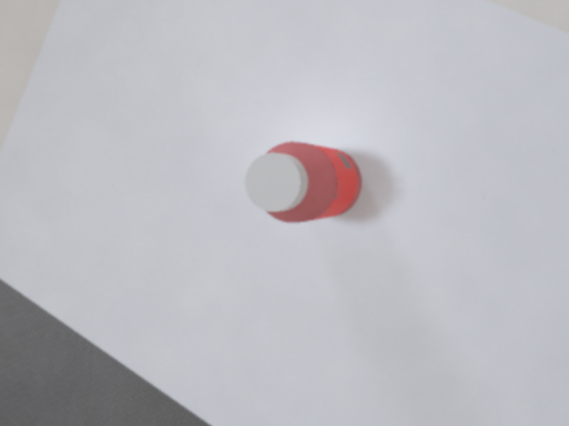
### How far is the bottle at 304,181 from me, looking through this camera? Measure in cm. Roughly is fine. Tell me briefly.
Roughly 36 centimetres from the viewpoint.

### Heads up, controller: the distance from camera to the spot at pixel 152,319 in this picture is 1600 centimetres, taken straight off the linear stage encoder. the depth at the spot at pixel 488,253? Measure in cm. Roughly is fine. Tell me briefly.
About 43 centimetres.

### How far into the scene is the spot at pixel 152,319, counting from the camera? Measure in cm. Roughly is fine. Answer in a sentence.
It looks closer to 50 centimetres, so I'd double-check that 1600 centimetres.

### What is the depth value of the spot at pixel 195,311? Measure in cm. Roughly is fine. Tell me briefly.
Estimated at 49 centimetres.

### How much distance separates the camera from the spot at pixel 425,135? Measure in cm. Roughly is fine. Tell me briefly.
Approximately 44 centimetres.

